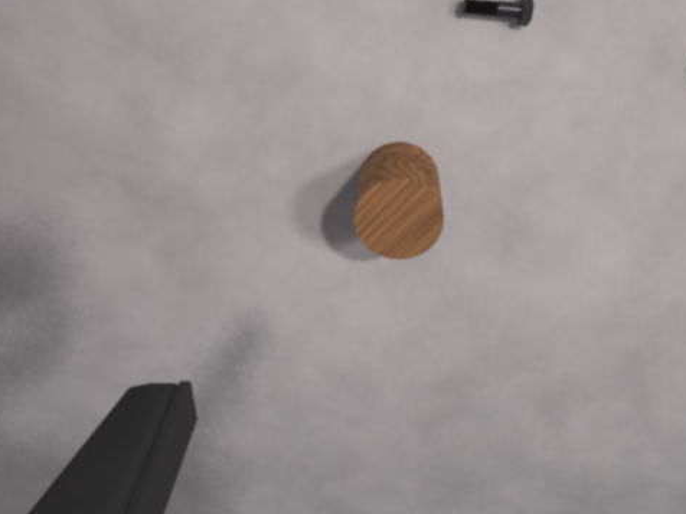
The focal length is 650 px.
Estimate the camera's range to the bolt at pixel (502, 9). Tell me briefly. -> Roughly 12.7 inches.
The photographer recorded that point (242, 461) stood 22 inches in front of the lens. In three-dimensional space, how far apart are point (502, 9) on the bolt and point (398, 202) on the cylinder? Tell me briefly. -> 4.7 inches
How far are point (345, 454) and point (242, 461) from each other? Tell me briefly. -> Straight line: 3.5 inches.
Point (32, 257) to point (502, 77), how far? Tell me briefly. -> Straight line: 13.5 inches.
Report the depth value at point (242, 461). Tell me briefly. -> 22 inches from the camera.
